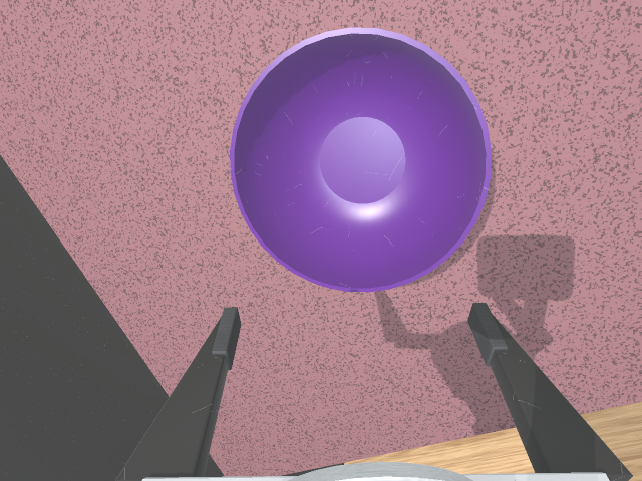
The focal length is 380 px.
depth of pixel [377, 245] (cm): 28.9
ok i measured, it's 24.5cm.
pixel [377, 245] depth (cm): 24.5
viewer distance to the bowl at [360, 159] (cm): 24.4
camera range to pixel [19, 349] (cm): 142.7
